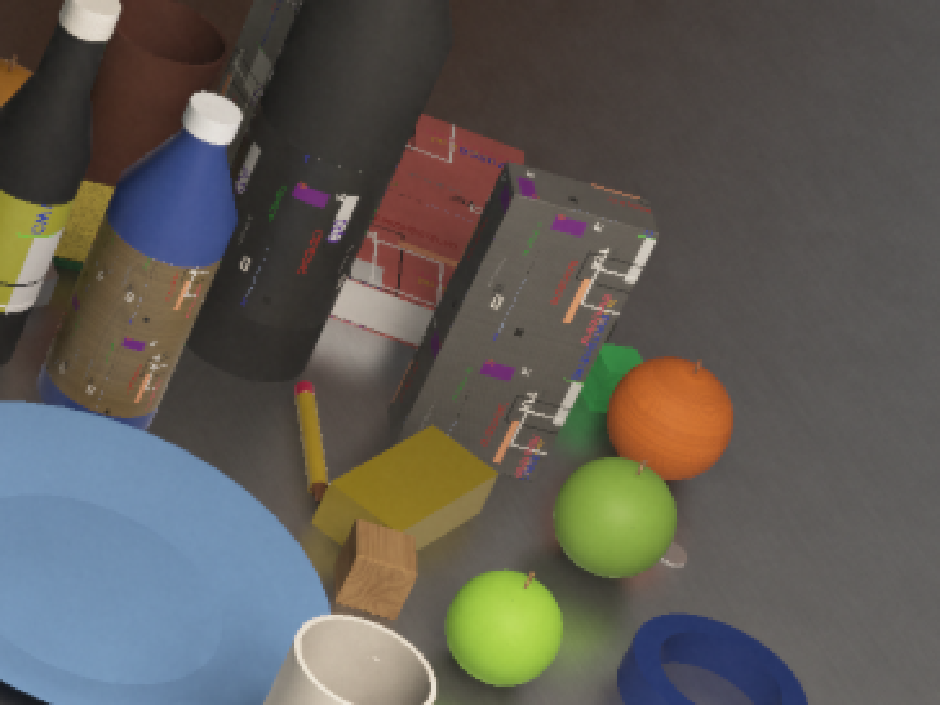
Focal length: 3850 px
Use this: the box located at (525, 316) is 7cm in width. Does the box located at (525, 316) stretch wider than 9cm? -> No
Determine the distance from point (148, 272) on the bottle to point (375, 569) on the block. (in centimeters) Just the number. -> 15
